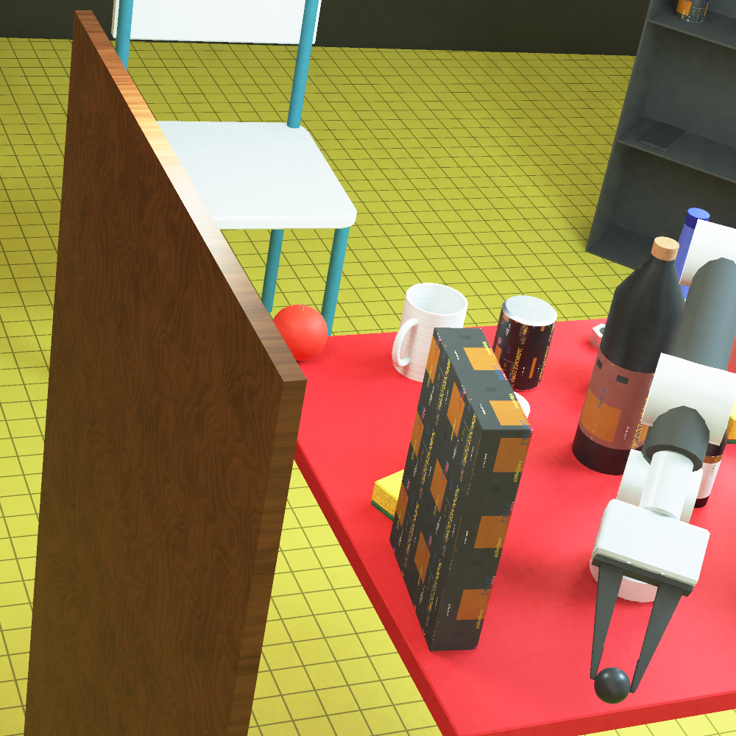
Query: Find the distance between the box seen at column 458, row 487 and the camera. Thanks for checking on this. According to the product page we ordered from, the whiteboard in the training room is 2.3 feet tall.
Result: About 5.6 feet
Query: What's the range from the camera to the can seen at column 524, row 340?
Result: About 7.3 feet
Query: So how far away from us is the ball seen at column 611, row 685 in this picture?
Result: About 5.2 feet
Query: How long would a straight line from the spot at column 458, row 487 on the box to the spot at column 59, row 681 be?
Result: About 2.6 feet
